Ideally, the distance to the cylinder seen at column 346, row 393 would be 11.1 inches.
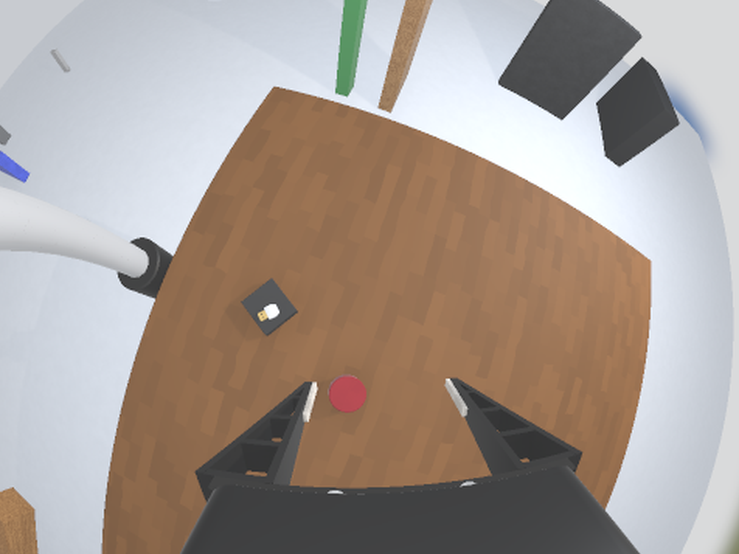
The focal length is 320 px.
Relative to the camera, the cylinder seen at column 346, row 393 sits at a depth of 16.4 inches.
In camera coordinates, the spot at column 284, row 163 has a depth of 20.3 inches.
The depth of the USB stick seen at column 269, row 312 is 16.8 inches.
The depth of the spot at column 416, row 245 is 20.2 inches.
